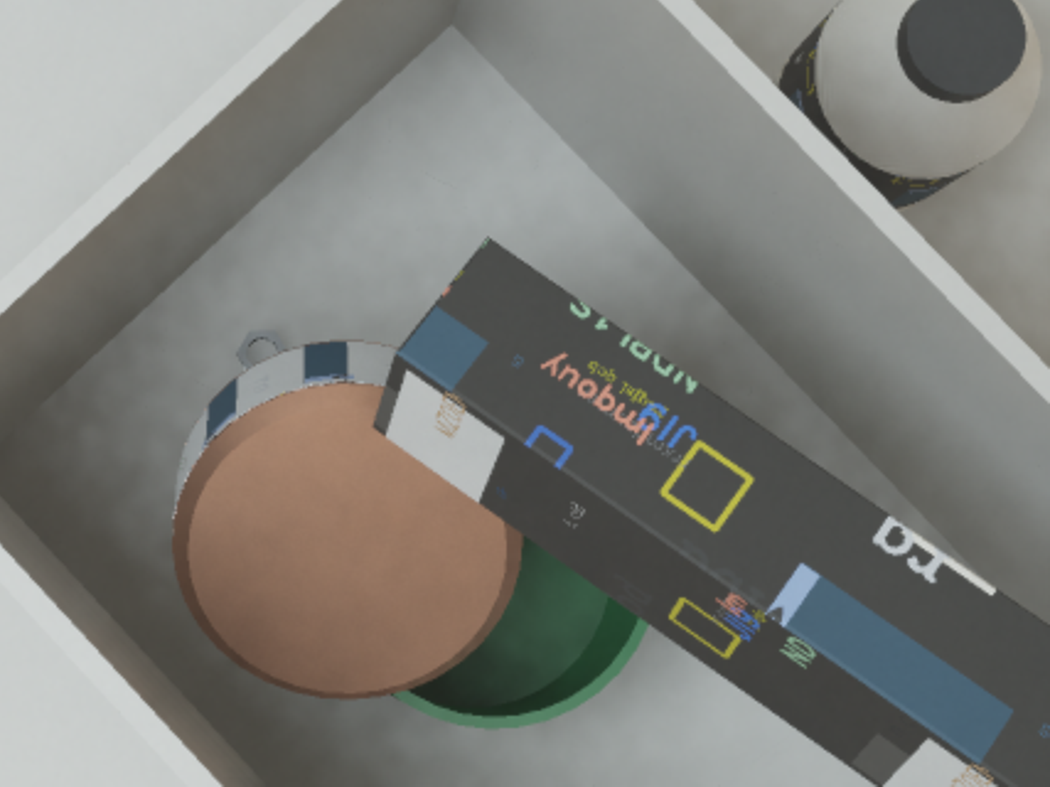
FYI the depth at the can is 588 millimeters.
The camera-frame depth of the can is 588 millimeters.
